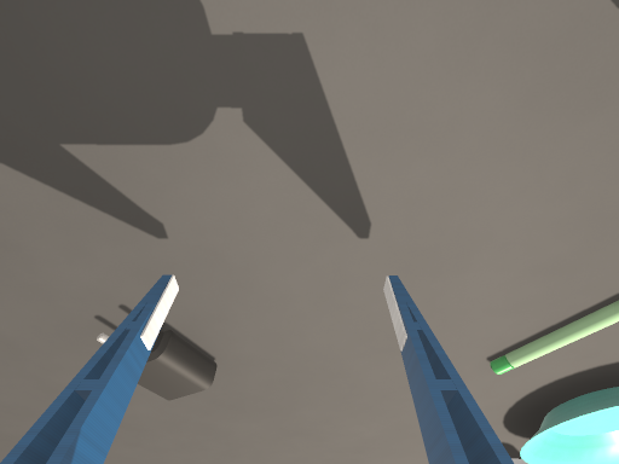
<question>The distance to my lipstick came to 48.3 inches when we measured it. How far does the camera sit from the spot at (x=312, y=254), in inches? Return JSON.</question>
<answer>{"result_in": 5.3}</answer>
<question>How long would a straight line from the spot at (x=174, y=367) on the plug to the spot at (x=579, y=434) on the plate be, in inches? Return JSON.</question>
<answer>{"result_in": 14}</answer>
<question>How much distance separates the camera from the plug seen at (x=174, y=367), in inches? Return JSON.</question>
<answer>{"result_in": 6.3}</answer>
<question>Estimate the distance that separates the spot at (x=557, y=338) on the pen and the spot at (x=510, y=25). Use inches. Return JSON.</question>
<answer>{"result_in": 6.8}</answer>
